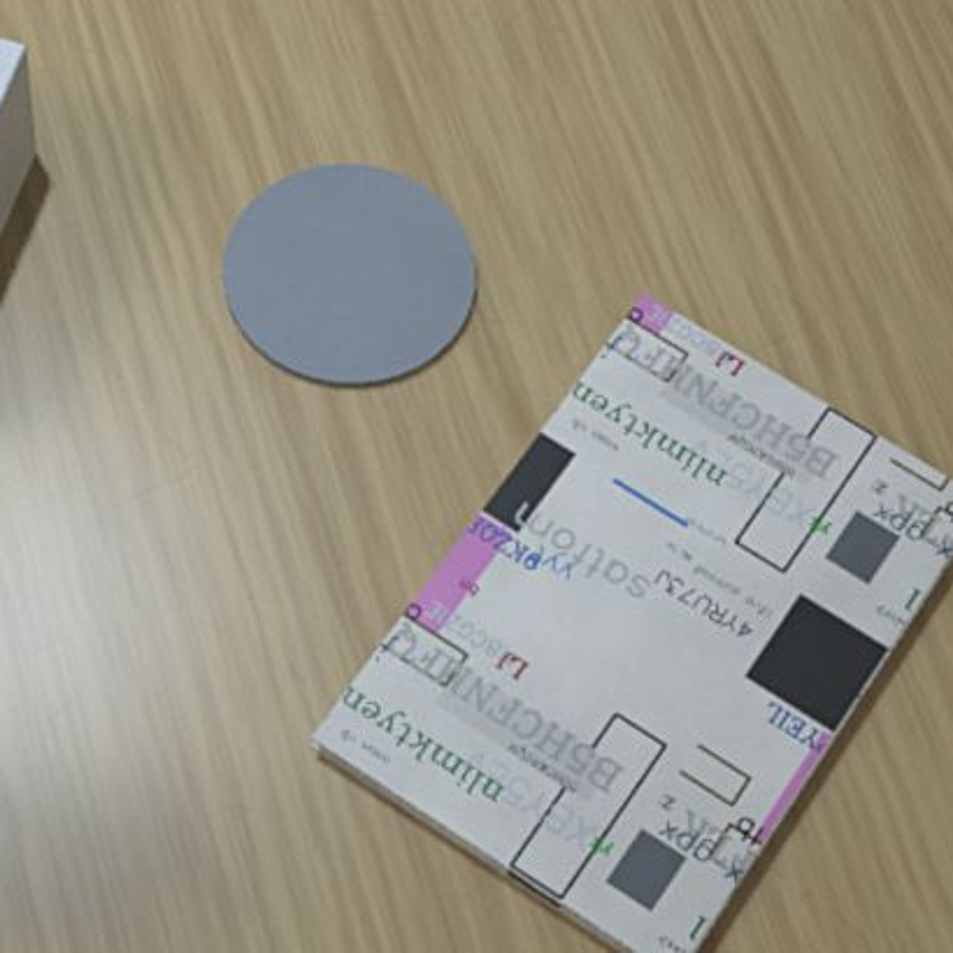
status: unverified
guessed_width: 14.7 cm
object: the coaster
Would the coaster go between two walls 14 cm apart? Yep.
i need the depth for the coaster About 112.9 cm.
